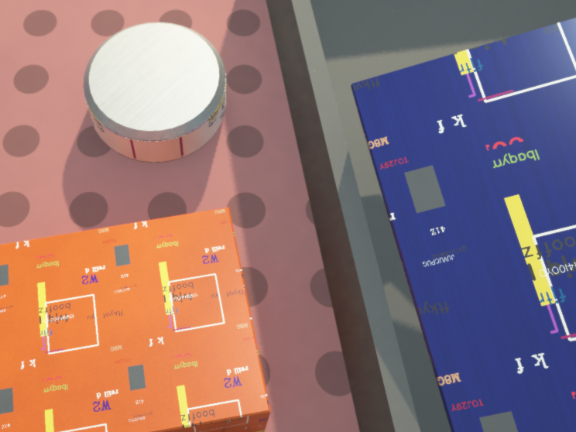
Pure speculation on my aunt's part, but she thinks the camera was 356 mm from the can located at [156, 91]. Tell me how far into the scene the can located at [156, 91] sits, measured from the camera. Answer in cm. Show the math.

True span ≈ 8.2 cm
Opposite edges: (84, 92), (225, 92)
Apparent span = 225 - 84 = 141 px
Focal length ≈ 740 px
Depth = focal length * true span / apparent span = 740 * 8.2 / 141 = 43.0 cm
